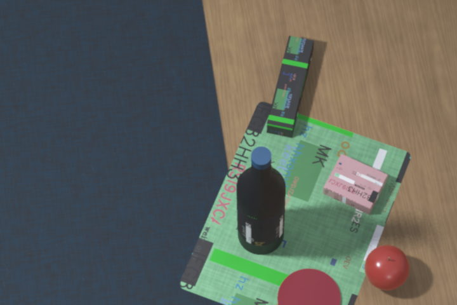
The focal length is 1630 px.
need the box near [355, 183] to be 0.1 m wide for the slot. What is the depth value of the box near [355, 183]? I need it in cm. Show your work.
True size ≈ 8.6 cm
Endpoints: (331, 173), (379, 194)
Size in pixels = √((379 − 331)² + (194 − 173)²) = 52 px
Distance = focal length × true size / size in pixels = 1630 × 8.6 / 52 = 269.6 cm
